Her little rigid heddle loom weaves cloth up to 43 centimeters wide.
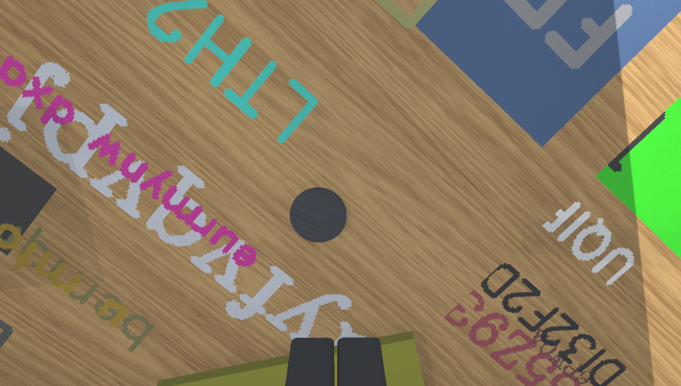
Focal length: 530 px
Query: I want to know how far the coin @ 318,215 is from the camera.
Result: 19.2 centimeters.
